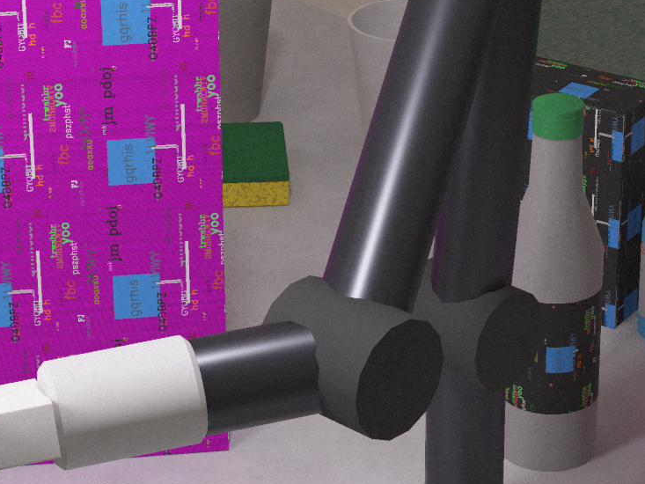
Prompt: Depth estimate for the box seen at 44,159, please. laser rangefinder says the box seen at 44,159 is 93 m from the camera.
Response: That 93 m doesn't fit this picture. I'd estimate 1.65 m.

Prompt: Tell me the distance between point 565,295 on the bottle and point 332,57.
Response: Around 0.69 m, point to point.

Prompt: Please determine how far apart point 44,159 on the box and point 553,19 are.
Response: I get 3.14 m.

